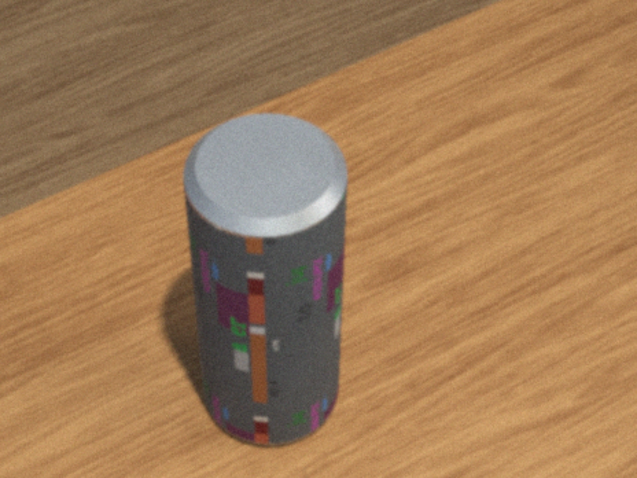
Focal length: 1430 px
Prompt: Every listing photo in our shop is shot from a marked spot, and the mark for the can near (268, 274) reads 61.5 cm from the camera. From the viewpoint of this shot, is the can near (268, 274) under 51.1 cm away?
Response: No.

